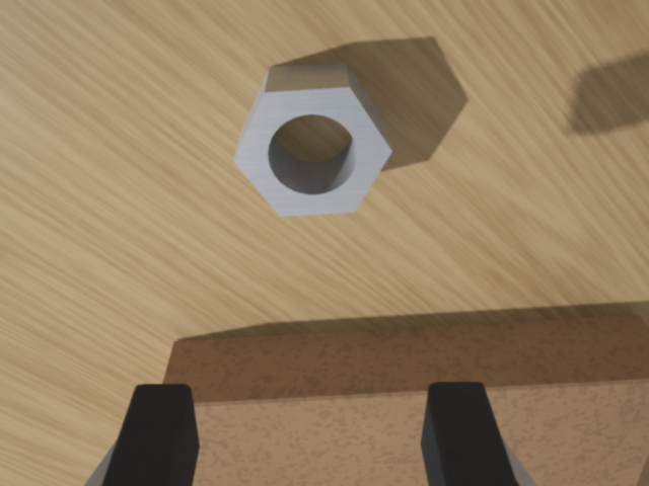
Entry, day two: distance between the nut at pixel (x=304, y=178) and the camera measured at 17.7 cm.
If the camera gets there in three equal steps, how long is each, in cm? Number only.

5.9

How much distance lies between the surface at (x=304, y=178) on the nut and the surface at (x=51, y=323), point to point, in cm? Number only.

12

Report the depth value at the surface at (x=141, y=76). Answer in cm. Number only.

17

